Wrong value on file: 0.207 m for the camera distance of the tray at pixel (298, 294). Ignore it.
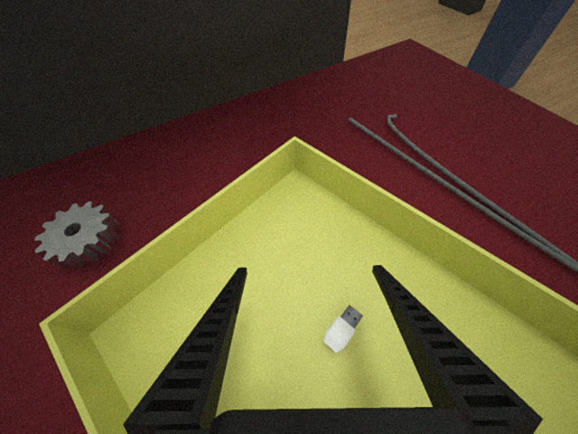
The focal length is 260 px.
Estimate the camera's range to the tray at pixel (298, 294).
About 0.201 m.

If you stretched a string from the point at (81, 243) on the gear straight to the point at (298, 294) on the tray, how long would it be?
About 0.186 m.

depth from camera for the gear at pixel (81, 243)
About 0.215 m.

